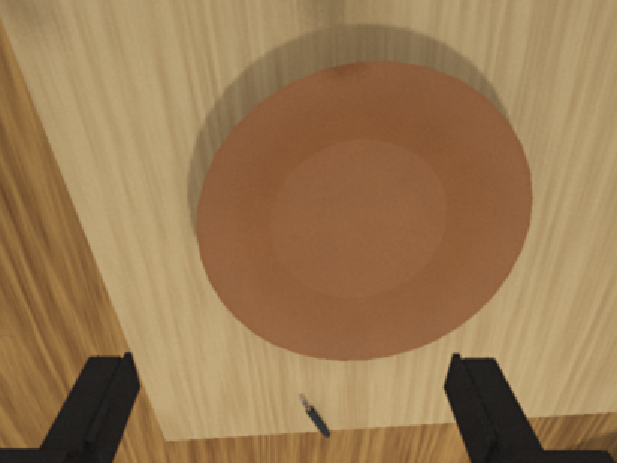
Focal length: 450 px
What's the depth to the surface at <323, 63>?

0.21 metres

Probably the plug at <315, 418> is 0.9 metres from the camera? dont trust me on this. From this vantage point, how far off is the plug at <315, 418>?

0.32 metres

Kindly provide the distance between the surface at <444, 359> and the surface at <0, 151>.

0.29 metres

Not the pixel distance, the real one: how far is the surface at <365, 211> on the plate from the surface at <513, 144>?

0.08 metres

